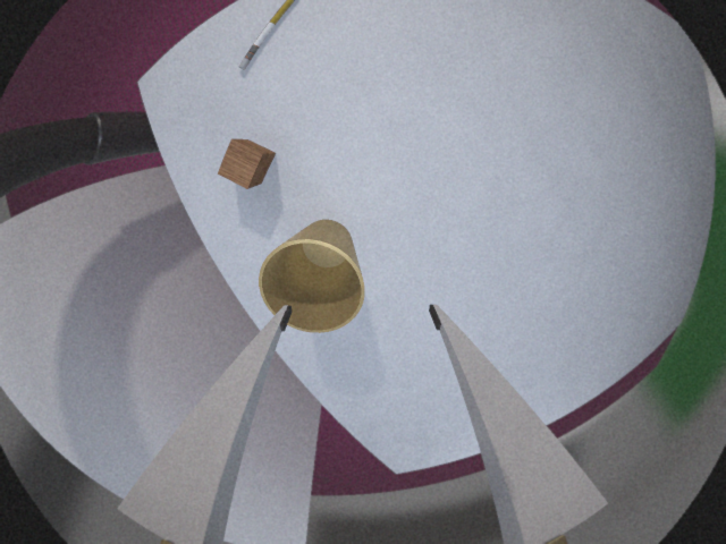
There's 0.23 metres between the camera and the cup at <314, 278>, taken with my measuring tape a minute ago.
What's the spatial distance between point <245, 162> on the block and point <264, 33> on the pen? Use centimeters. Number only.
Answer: 13
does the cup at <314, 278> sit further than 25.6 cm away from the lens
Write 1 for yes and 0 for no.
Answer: 0
